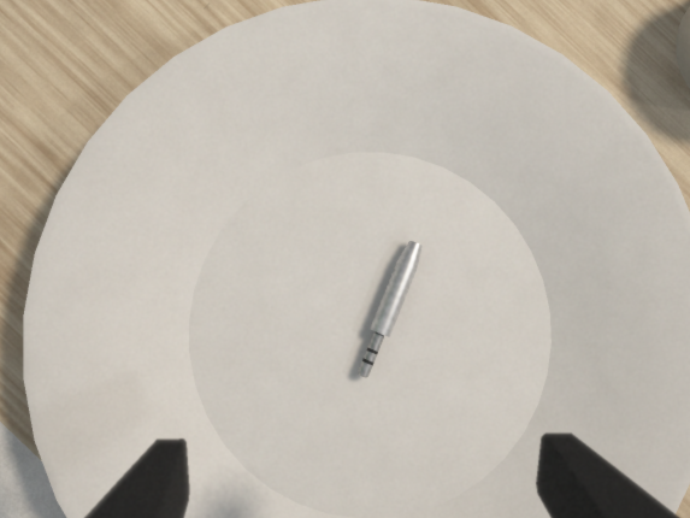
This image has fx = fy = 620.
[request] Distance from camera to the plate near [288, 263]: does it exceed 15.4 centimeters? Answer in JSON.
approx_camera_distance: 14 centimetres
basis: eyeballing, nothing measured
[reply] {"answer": true}
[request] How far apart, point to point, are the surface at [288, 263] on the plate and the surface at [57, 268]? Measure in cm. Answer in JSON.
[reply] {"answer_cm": 6.6}
